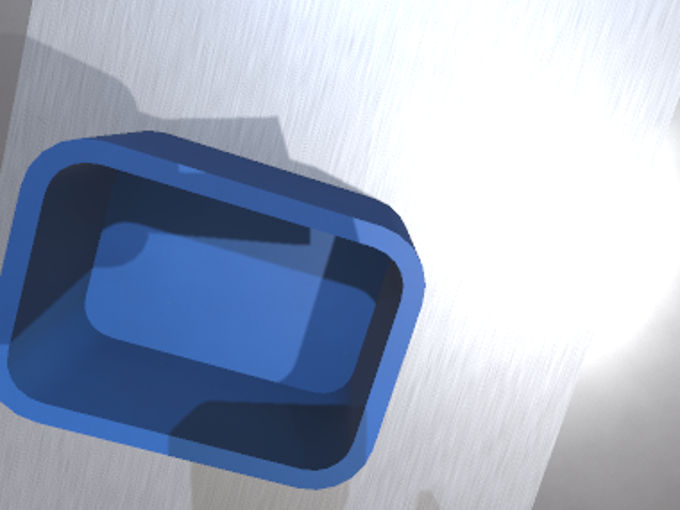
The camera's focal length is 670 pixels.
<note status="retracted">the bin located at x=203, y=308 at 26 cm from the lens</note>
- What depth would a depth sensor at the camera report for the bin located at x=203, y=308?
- 26.6 cm
